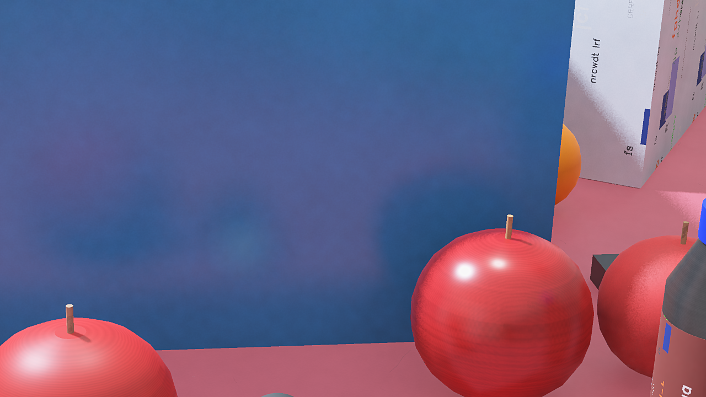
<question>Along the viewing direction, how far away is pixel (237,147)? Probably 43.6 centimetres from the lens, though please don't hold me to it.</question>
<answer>It's 56.5 centimetres away.</answer>
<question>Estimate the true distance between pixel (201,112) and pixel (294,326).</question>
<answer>Looks like 11.2 centimetres.</answer>
